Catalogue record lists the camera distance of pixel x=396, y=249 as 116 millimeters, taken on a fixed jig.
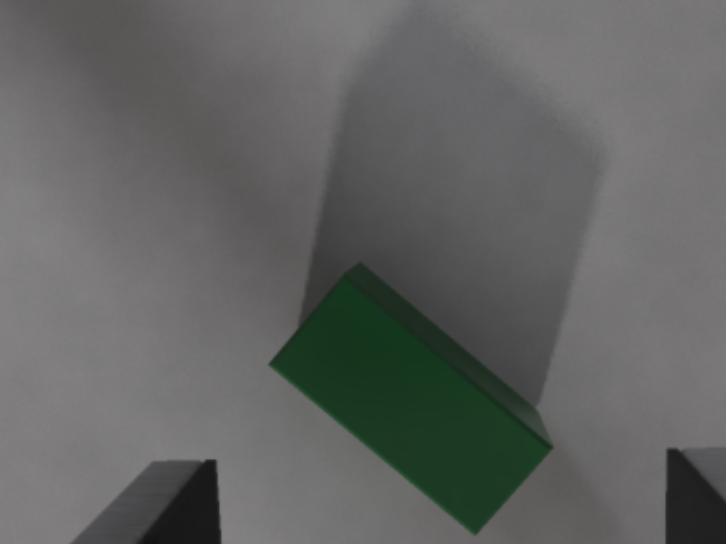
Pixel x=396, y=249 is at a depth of 116 millimeters.
